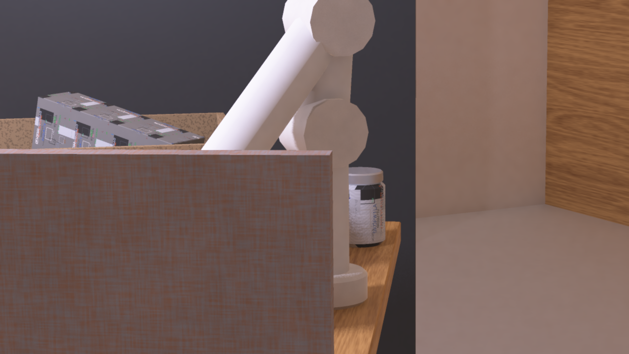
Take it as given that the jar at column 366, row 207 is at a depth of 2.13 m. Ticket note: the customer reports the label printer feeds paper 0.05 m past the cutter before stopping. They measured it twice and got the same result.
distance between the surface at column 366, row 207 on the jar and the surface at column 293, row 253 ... 1.11 m
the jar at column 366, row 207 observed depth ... 2.13 m
